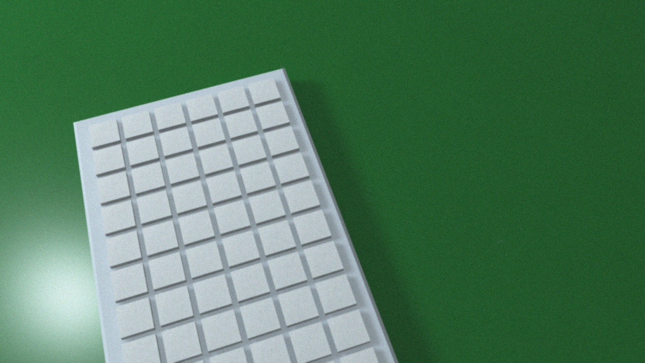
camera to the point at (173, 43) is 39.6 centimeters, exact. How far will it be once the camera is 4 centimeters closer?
That would be 35.6 centimeters.
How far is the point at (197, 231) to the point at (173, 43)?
I get 15.3 centimeters.
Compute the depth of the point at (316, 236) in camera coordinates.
The camera is 30.3 centimeters from the point at (316, 236).
